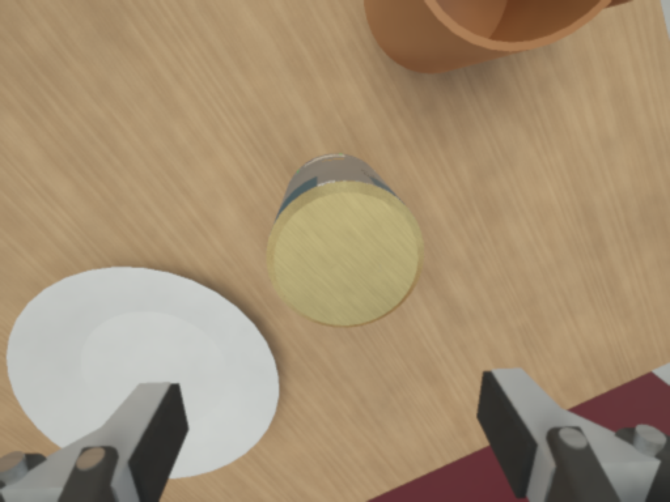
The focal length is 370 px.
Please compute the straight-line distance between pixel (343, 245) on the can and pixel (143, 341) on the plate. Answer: 224 mm.
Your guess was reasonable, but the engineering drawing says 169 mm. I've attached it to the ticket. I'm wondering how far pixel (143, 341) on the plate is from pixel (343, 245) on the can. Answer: 169 mm.
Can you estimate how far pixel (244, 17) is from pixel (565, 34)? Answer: 135 mm.
